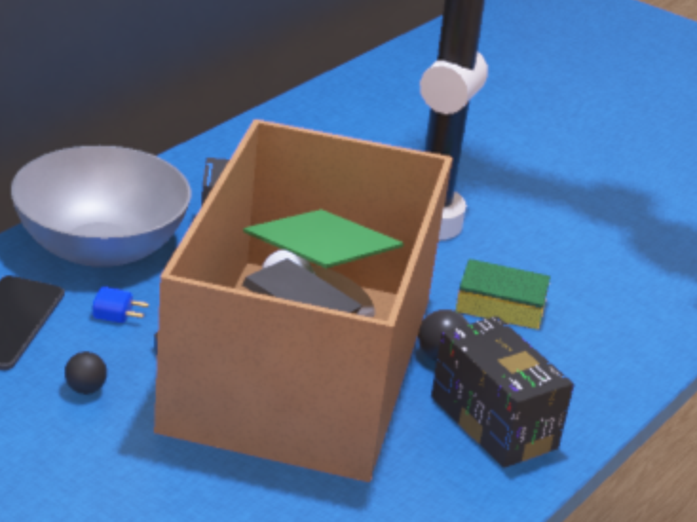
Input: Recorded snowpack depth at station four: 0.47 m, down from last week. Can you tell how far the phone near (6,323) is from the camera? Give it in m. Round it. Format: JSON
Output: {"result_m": 1.5}
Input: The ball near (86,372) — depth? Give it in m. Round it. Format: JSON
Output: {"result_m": 1.4}
